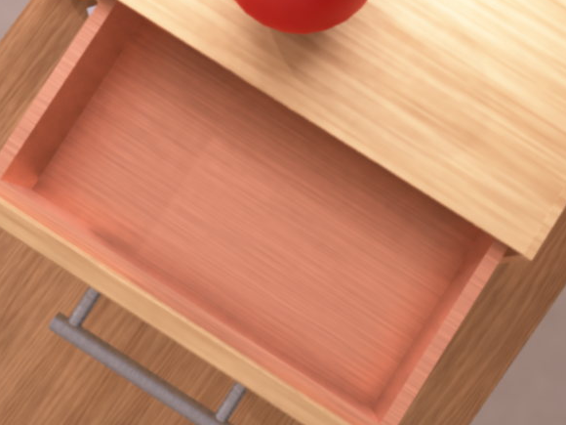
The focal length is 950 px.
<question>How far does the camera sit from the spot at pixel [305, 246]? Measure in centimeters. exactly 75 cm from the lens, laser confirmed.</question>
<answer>75 cm</answer>
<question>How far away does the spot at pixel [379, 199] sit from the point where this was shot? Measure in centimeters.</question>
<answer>~75.2 cm</answer>
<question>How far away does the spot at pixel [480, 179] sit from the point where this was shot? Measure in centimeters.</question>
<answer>~64.4 cm</answer>
